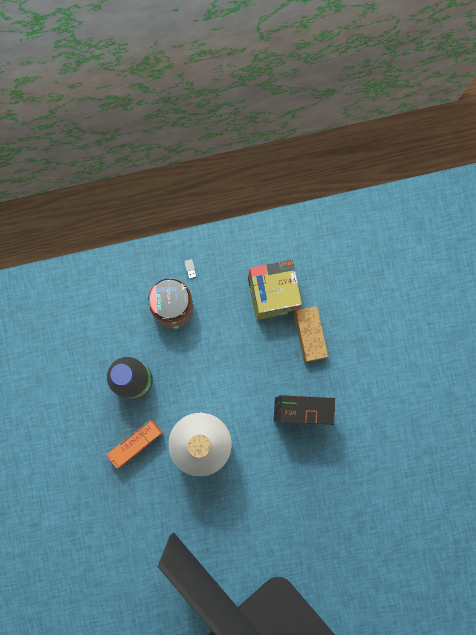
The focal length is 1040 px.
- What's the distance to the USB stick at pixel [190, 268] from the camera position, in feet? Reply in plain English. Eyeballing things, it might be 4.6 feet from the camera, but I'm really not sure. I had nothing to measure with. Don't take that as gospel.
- Around 5.6 feet.
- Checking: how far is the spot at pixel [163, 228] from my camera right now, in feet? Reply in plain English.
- 7.9 feet.
